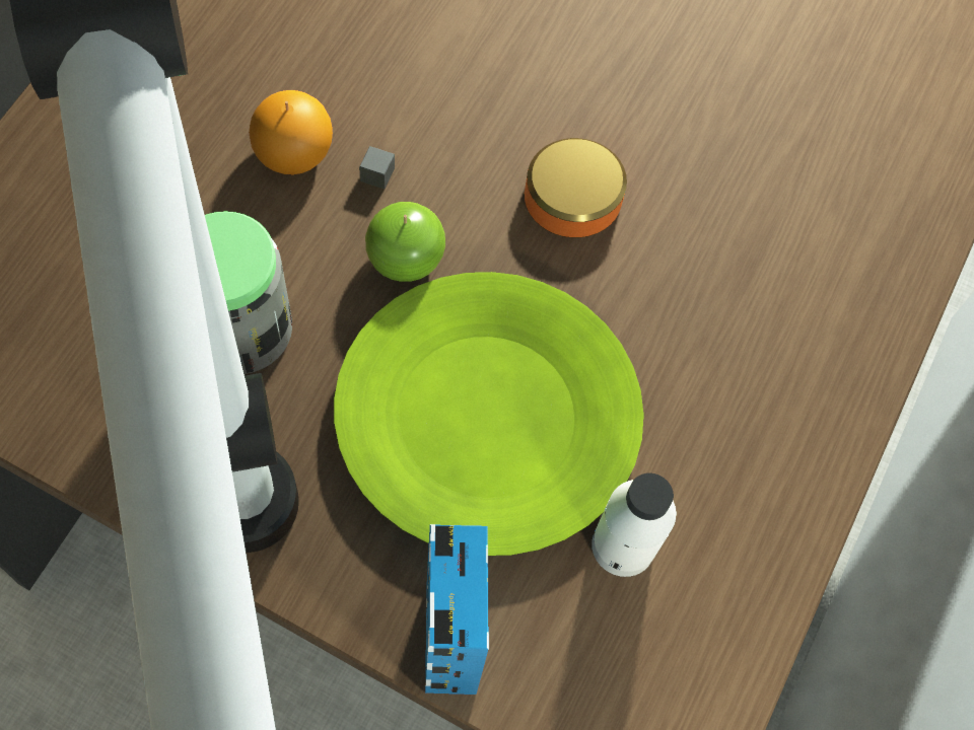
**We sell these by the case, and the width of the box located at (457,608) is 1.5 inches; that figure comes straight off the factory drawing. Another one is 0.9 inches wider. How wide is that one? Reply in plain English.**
That comes to 2.4 inches.

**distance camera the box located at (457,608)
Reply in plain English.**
The camera is separated from the box located at (457,608) by 31.2 inches.

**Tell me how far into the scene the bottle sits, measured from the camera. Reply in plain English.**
The distance between the lens and the bottle is 34 inches.

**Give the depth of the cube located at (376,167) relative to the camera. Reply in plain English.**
The depth at the cube located at (376,167) is 42.9 inches.

